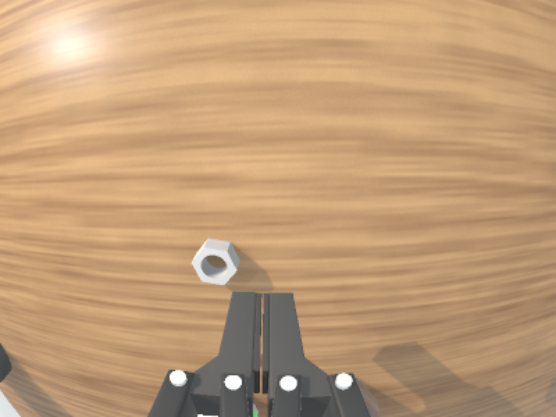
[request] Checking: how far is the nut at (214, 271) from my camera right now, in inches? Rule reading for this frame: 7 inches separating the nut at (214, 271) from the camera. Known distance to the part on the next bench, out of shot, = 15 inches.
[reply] 7
